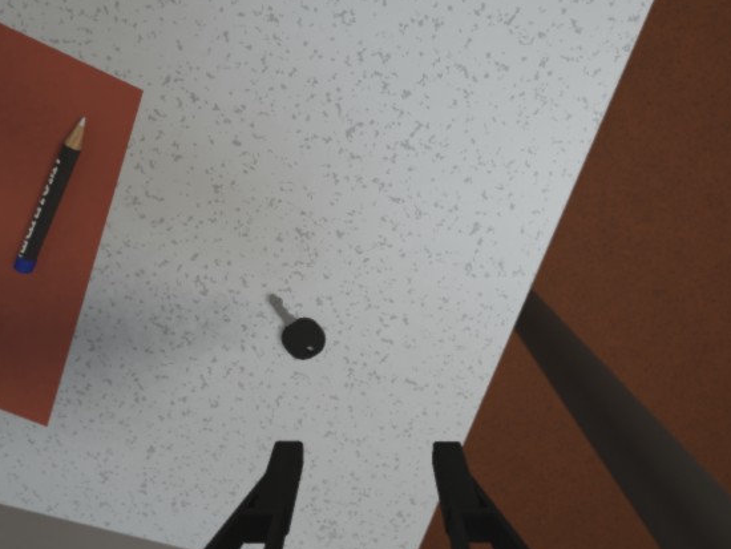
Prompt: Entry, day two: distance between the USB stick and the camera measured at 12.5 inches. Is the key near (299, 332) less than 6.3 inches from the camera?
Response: nope

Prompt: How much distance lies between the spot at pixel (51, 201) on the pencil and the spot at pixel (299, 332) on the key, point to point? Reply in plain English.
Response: Approximately 5.5 inches.

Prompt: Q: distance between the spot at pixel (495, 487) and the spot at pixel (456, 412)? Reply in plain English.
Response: That's roughly 49.6 inches.

